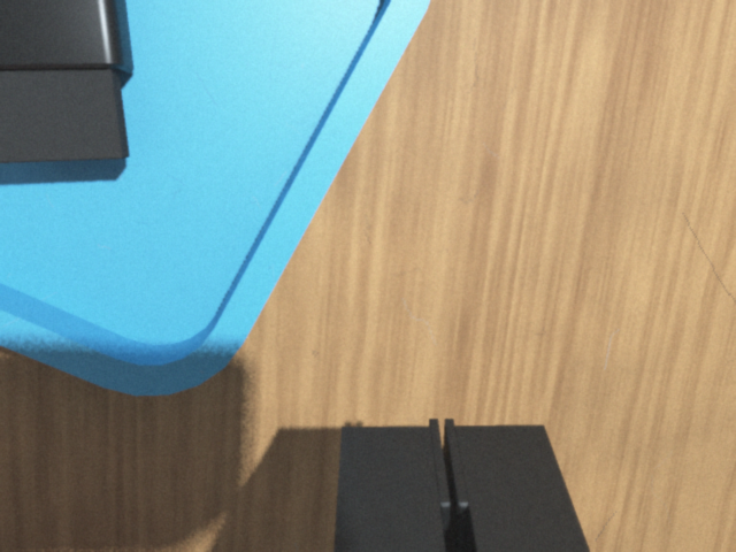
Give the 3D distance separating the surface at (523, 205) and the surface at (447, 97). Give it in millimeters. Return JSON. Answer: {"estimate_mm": 29}
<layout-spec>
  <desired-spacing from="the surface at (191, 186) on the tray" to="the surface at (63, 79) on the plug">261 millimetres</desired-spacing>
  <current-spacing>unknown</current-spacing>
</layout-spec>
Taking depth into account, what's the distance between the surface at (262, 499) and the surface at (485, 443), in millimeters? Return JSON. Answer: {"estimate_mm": 65}
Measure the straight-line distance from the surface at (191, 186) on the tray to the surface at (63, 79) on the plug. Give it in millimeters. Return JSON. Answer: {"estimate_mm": 27}
